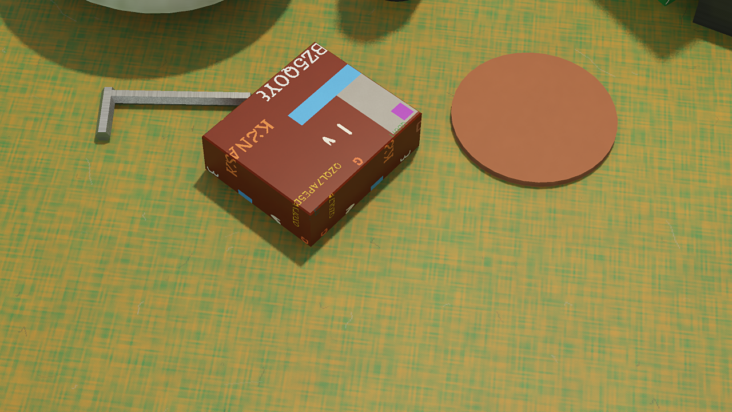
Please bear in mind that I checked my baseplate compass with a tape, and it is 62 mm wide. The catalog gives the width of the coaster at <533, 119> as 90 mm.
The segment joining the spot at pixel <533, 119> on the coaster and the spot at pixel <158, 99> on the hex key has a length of 205 mm.
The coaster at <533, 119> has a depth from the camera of 776 mm.
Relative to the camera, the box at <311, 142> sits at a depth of 731 mm.
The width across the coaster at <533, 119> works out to 90 mm.
